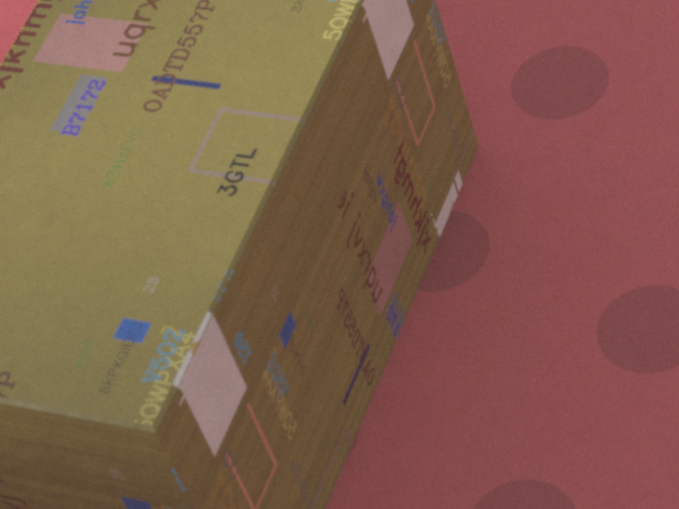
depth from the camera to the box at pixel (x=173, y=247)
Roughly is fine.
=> 0.41 meters
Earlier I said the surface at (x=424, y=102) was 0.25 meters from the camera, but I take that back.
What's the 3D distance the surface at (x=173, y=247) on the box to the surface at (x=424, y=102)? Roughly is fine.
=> 0.08 meters
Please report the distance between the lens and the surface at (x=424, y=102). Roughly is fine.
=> 0.47 meters
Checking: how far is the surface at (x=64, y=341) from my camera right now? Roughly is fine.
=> 0.4 meters
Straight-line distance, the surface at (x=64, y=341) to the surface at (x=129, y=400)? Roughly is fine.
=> 0.02 meters
